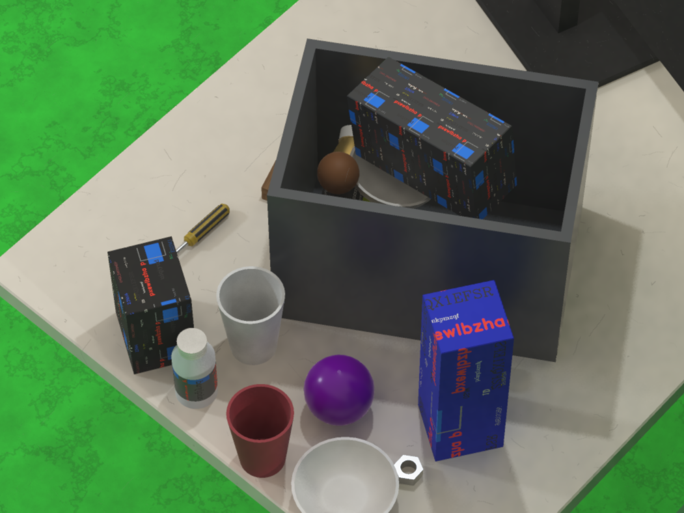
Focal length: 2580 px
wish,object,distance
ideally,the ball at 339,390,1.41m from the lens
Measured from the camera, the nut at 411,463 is 2.6m away.
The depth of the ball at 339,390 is 2.58m.
